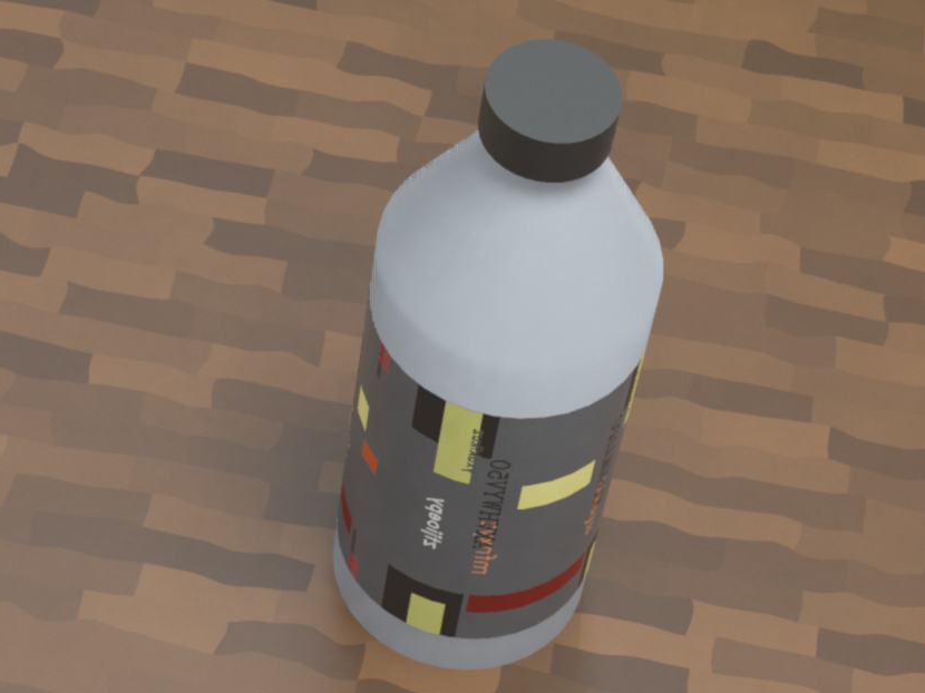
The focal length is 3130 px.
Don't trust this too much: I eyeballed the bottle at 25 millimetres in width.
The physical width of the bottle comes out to 65 millimetres.
